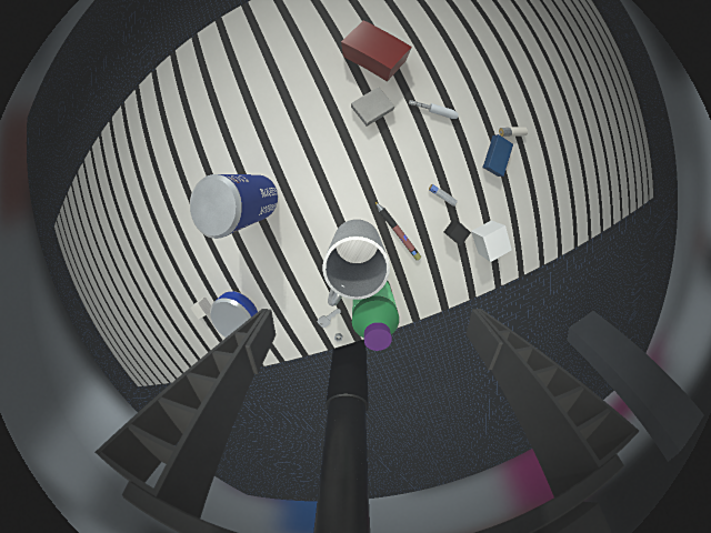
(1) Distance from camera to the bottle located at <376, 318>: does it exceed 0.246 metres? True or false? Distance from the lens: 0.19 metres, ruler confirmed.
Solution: false
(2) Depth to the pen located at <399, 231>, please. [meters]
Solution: around 0.235 metres
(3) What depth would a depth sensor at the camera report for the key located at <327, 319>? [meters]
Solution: around 0.276 metres
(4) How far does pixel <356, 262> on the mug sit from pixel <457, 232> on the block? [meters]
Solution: around 0.109 metres
